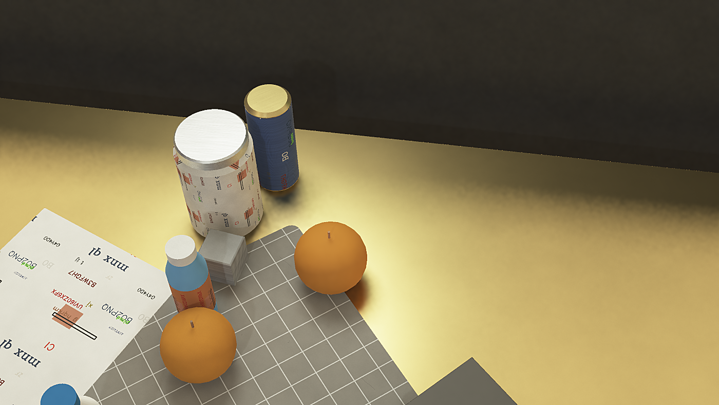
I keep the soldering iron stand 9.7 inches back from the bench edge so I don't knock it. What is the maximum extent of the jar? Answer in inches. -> Around 5.5 inches long.
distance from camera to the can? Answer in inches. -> Looks like 40.3 inches.
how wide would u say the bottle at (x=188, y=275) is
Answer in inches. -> I'd say 1.6 inches.
